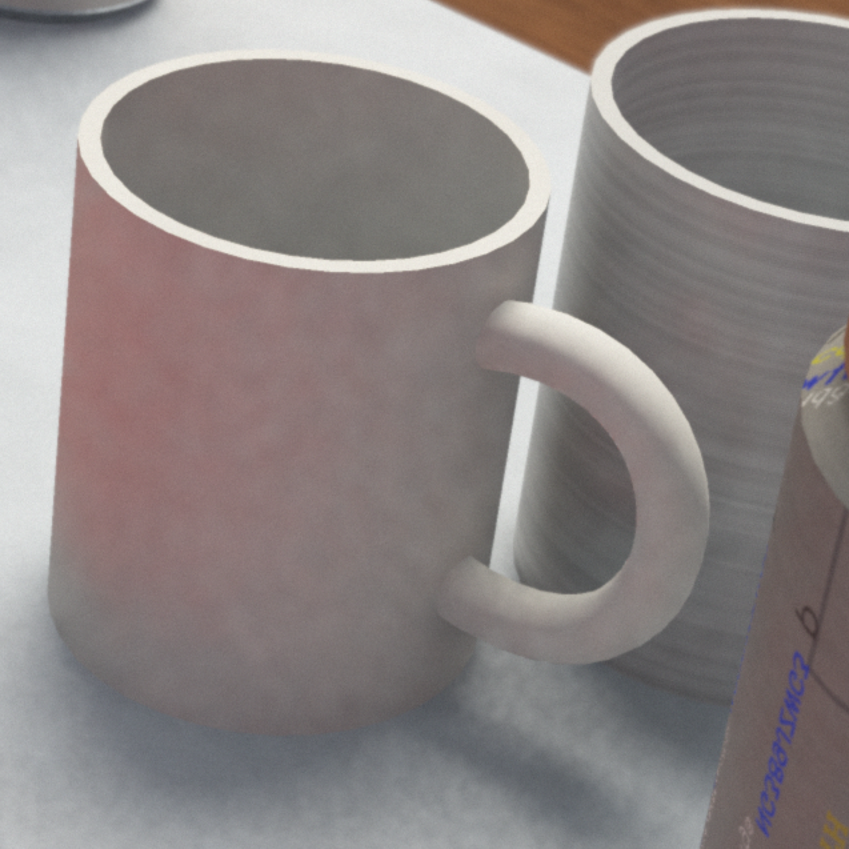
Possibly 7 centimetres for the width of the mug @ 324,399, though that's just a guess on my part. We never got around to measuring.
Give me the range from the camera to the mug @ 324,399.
39 centimetres
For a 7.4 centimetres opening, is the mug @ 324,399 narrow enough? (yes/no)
no
